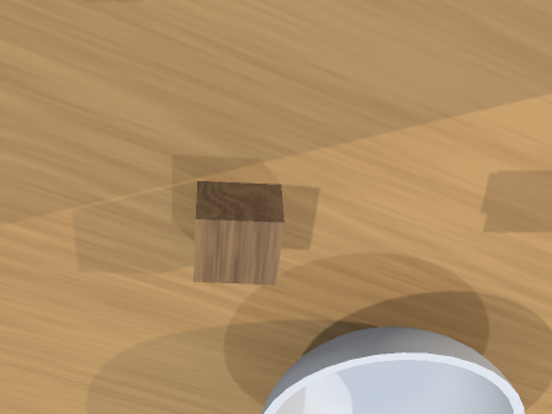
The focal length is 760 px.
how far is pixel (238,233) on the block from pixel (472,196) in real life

2.5 inches

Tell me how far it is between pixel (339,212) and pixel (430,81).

1.7 inches

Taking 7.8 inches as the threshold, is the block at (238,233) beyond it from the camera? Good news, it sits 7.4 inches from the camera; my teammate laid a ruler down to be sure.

nope

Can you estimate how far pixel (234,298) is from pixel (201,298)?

0.4 inches

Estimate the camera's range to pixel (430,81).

7.1 inches

